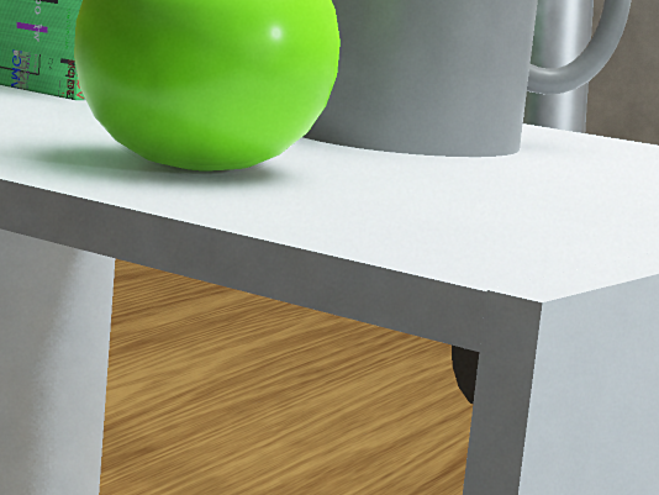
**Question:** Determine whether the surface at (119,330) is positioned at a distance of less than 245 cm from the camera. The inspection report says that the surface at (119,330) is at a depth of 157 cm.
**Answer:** yes

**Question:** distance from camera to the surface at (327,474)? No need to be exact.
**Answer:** The depth is 122 cm.

